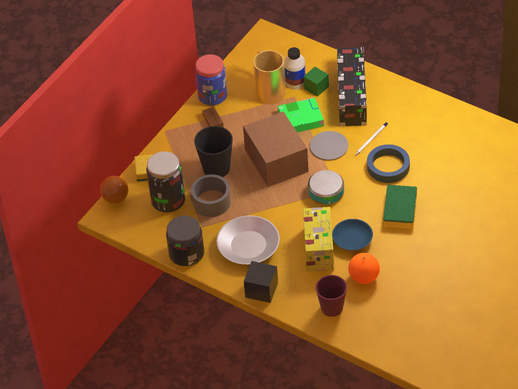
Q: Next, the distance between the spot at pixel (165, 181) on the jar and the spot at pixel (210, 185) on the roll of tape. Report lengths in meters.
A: I'd say 0.15m.
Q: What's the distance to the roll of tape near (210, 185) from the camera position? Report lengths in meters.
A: The roll of tape near (210, 185) sits about 4.29m away.
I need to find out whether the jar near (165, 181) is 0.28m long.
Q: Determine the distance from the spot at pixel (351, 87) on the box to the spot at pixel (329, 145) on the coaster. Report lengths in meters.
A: 0.16m
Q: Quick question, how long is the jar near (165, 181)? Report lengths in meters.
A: I'd say 0.15m.
